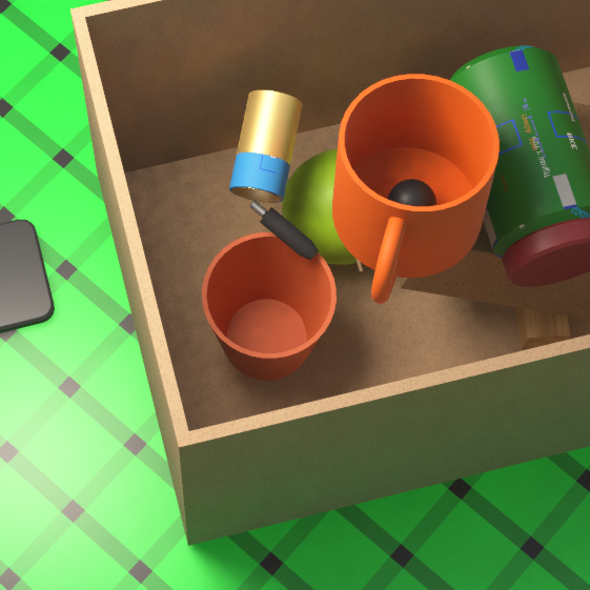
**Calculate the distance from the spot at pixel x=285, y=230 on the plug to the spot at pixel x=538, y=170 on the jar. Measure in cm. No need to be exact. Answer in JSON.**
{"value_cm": 16}

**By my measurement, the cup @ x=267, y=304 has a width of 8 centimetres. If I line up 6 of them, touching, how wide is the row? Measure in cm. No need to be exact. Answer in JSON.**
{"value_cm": 48}

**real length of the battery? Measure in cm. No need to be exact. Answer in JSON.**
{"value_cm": 6}

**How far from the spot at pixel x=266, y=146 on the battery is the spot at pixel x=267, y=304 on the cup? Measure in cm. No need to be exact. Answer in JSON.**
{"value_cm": 13}

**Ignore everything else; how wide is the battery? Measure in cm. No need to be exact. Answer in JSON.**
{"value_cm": 3}

